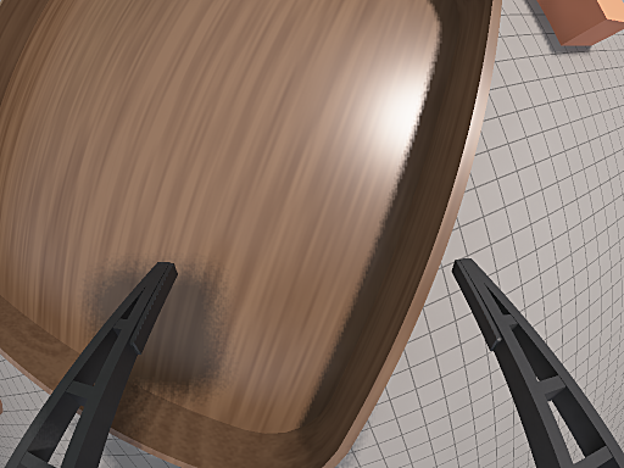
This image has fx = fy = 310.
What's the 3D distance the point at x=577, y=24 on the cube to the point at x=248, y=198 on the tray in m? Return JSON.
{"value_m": 0.182}
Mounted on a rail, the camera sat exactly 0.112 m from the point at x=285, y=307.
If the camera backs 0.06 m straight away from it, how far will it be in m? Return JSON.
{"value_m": 0.172}
